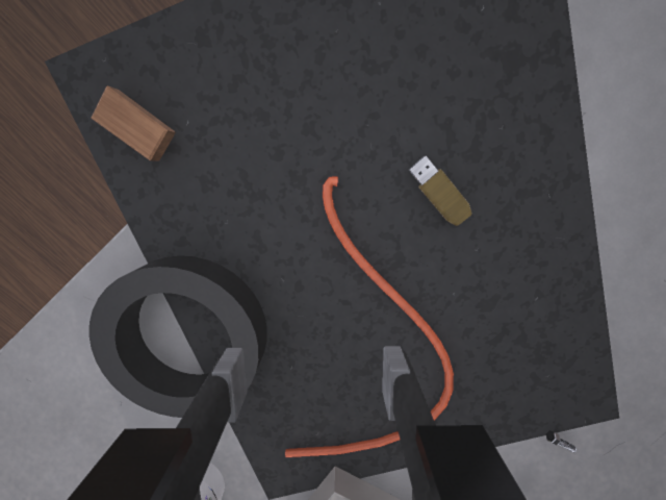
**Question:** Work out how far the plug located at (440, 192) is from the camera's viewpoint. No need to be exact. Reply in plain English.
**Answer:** It's roughly 18 cm from the lens.

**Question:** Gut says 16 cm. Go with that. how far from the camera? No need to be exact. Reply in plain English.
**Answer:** 18 cm, roughly.

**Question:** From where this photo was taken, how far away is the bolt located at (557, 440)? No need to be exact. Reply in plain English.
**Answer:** 23 cm from the camera.

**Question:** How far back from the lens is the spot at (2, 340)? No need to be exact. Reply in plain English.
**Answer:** About 107 cm from the camera.

